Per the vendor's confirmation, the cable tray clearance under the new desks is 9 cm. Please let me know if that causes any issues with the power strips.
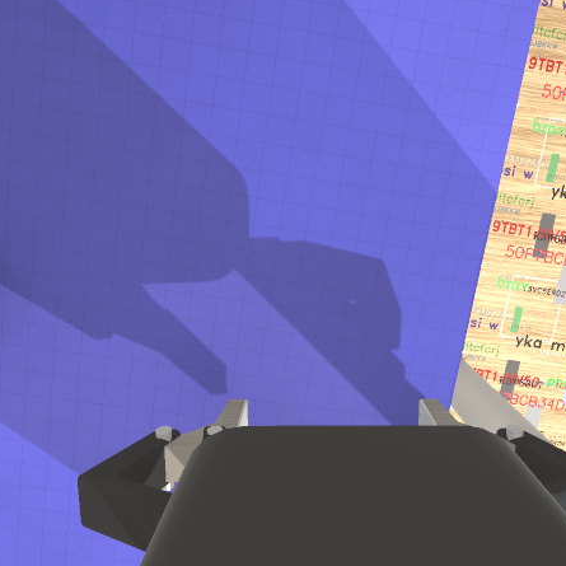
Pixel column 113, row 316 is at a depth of 16 cm.
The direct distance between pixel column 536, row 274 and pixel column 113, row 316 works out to 100 cm.
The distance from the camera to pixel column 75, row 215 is 16 cm.
